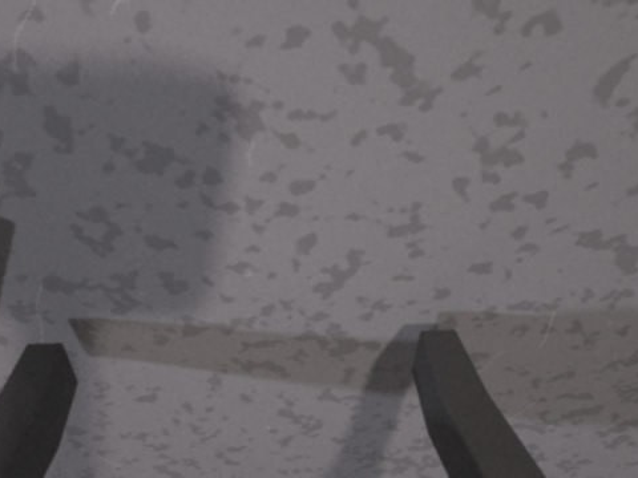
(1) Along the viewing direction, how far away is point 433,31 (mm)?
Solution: Approx. 79 mm.
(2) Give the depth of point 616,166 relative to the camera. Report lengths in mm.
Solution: Approx. 98 mm.
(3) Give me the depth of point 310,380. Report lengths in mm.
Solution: Approx. 139 mm.
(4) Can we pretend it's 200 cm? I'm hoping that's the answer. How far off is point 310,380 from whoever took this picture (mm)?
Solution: Approx. 139 mm.
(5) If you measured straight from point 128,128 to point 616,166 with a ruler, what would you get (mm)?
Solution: Approx. 79 mm.
